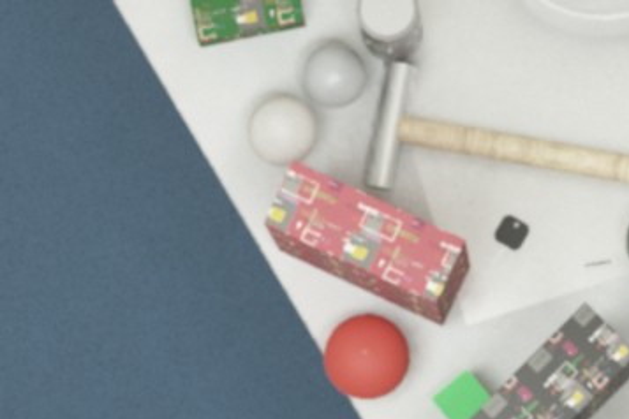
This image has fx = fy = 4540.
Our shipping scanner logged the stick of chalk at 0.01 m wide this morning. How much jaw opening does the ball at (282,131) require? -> About 0.06 m
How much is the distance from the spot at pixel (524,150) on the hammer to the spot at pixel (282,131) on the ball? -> About 0.21 m
